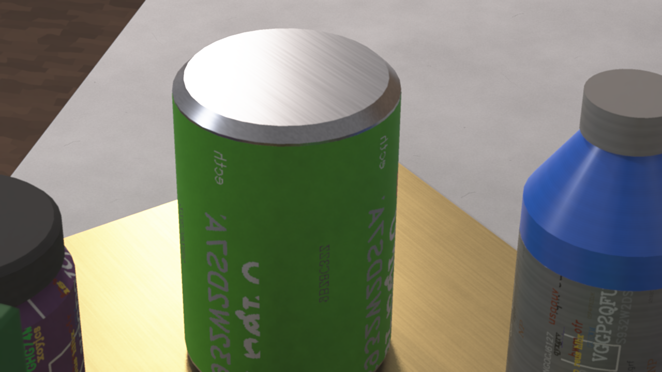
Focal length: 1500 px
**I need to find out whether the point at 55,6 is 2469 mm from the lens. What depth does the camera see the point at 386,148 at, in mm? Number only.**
477

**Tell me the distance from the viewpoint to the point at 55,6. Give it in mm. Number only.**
2458

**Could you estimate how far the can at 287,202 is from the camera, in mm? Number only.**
466

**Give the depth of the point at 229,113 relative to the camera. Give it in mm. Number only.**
462

